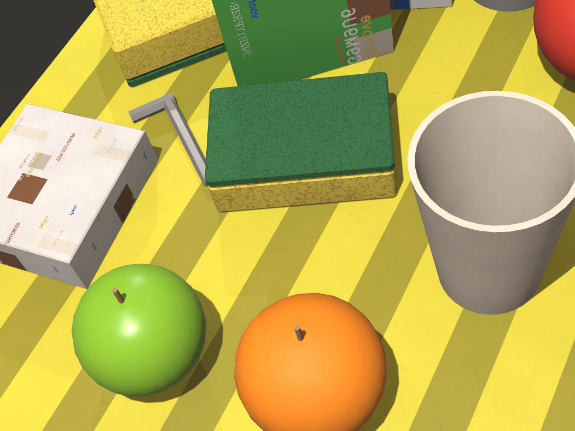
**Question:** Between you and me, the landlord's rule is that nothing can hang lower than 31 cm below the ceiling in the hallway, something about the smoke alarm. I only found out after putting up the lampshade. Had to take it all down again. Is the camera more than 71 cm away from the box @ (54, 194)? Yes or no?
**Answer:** No

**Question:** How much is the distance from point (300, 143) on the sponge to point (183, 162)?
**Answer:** That's roughly 8 cm.

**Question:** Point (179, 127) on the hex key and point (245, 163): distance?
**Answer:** I get 7 cm.

